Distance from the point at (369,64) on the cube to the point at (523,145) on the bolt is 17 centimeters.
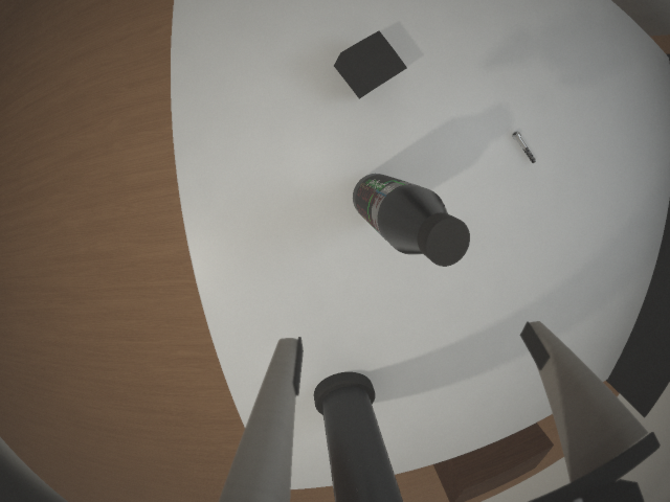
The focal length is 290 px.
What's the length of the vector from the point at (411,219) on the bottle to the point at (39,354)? Approximately 162.3 centimeters
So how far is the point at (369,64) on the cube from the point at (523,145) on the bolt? 17 centimeters
